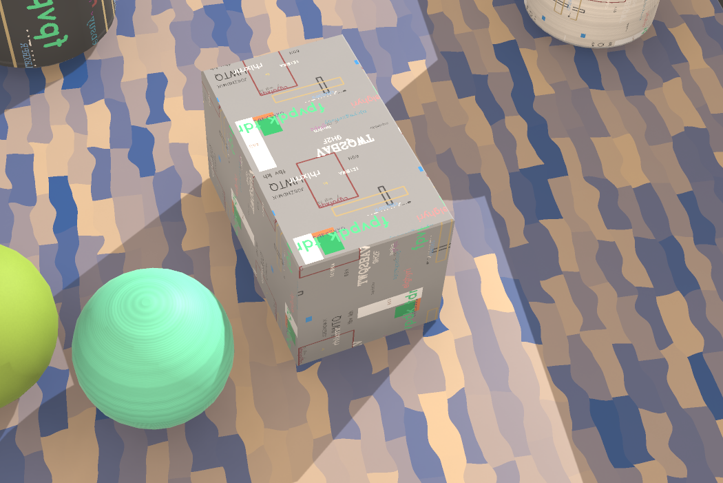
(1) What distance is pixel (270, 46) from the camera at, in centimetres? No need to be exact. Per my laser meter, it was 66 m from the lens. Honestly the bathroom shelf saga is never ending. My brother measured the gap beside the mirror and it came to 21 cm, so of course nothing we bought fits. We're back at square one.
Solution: About 66 cm, going by the photo. Is 66 m a typo?
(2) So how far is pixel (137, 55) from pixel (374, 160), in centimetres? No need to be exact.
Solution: 20 cm.
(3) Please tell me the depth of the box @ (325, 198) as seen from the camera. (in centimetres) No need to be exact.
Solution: 50 cm.
